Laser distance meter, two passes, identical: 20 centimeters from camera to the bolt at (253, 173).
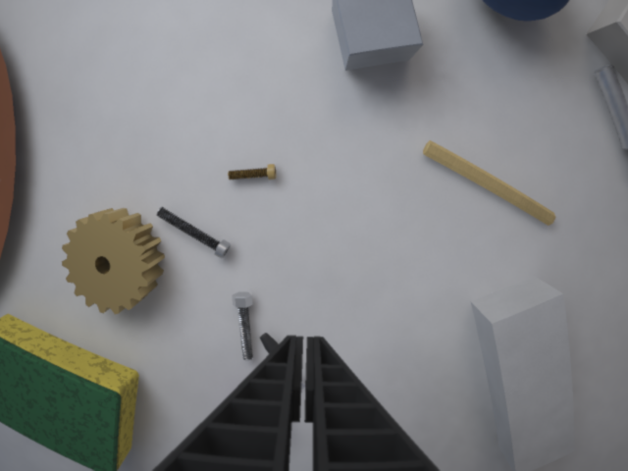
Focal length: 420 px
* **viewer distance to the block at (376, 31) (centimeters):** 16.1
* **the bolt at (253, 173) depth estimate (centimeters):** 20
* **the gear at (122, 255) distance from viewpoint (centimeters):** 19.2
